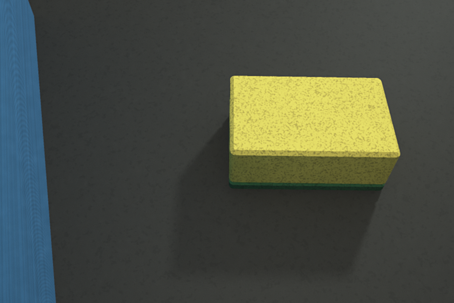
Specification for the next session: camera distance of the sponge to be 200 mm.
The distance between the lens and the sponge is 254 mm.
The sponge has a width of 89 mm.
